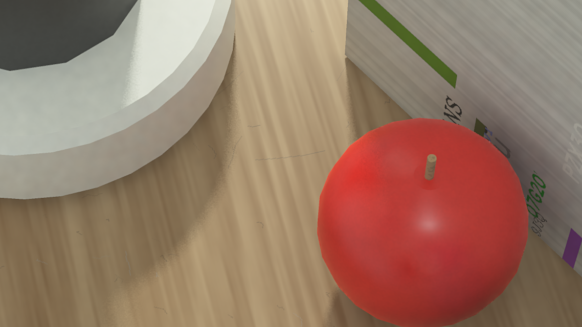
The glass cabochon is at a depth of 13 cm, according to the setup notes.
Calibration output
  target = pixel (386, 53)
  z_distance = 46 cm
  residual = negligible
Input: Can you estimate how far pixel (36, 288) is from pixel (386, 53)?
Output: Roughly 10 cm.
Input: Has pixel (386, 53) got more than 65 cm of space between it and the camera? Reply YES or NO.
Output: NO.
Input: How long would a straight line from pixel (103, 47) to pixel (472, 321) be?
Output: Roughly 11 cm.
